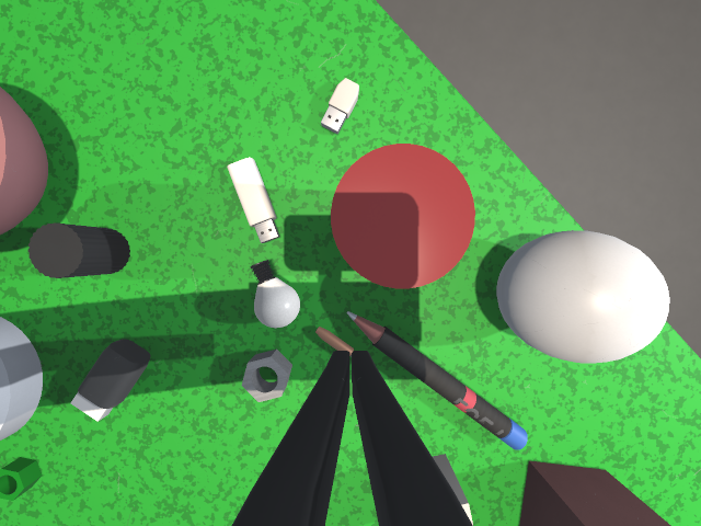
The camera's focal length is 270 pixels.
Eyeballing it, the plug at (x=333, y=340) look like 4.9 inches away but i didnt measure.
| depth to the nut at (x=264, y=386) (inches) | 6.7 |
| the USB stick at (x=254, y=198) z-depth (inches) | 6.4 |
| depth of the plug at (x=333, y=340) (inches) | 6.7 |
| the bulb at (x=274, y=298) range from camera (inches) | 5.9 |
